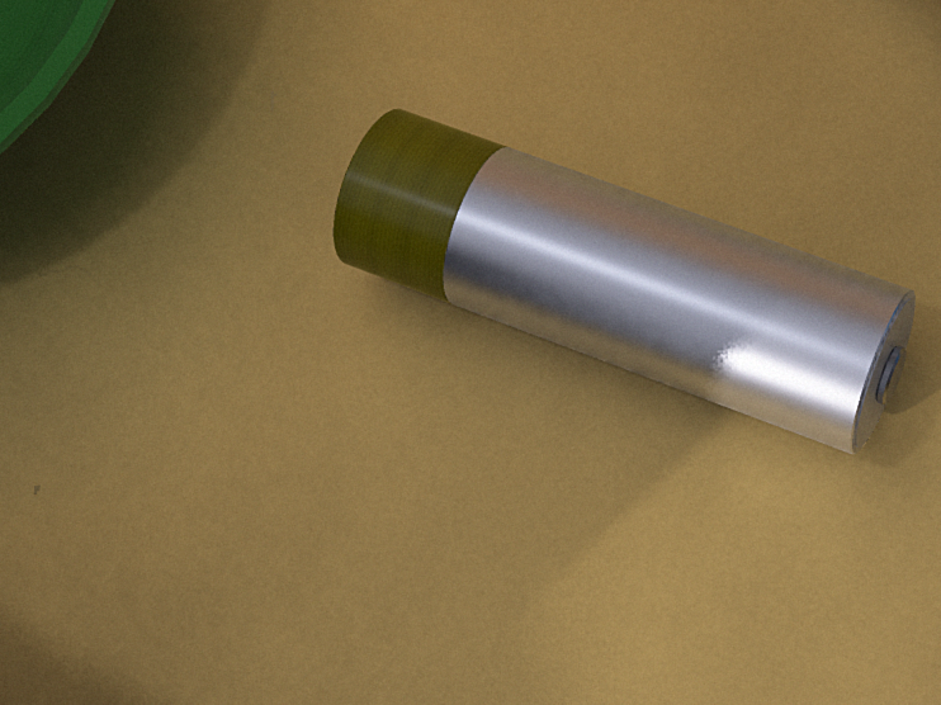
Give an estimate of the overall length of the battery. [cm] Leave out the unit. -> 7.2
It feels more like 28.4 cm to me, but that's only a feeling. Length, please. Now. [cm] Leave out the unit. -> 7.2
